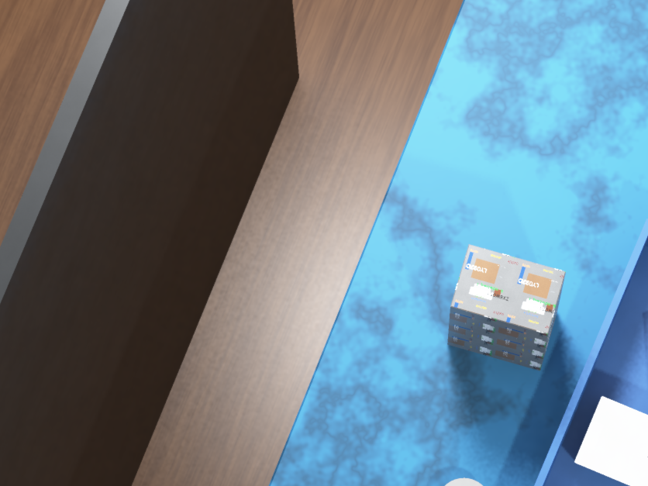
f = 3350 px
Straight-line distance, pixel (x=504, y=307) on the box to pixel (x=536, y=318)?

0.1 ft

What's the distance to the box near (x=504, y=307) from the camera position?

10.4 ft

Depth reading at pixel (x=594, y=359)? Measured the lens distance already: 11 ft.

11 ft

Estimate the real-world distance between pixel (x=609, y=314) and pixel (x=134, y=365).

2.5 ft

